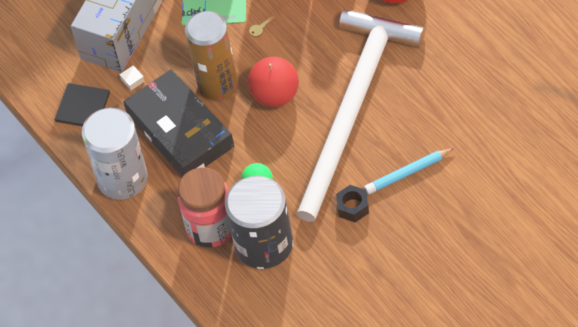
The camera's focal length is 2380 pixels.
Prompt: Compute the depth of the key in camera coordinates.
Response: 3.15 m from the camera.

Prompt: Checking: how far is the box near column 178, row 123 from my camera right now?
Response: Its depth is about 3.05 m.

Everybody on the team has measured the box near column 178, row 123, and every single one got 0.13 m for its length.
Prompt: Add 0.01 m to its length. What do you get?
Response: That comes to 0.14 m.

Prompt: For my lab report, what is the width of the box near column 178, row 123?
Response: 0.08 m

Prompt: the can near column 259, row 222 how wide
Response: 0.07 m wide.

